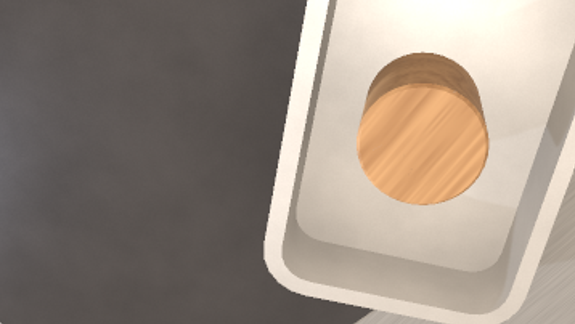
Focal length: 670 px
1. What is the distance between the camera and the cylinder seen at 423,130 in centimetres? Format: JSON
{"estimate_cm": 24.6}
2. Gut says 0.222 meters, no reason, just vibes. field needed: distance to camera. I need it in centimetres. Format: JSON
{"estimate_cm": 24.6}
